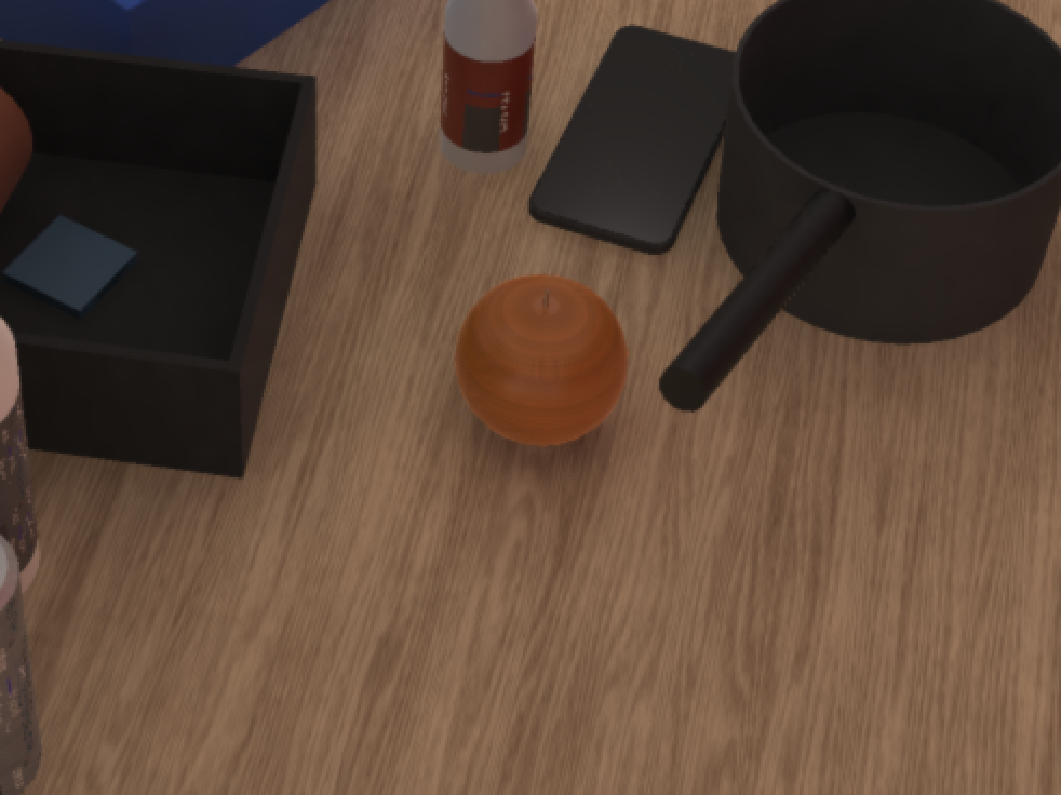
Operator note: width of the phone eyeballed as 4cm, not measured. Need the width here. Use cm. Something like 8cm.
